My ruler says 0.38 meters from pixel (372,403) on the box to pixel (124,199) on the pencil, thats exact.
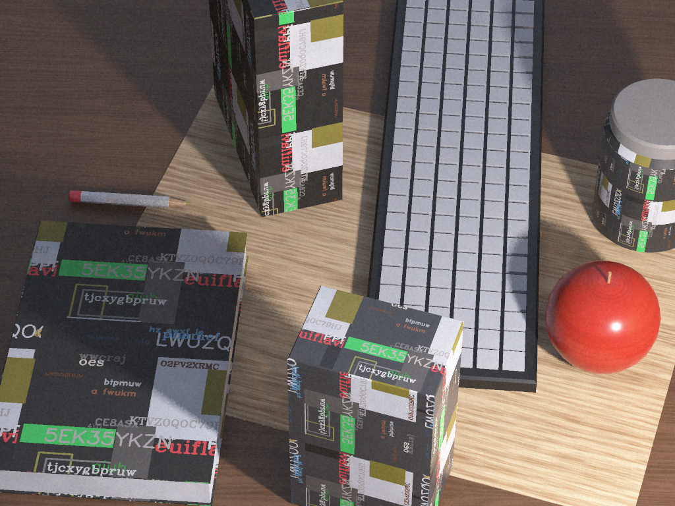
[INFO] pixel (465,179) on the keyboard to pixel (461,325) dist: 0.31 meters
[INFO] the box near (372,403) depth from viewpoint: 1.23 meters
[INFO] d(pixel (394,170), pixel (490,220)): 0.09 meters
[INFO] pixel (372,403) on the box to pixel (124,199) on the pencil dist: 0.38 meters
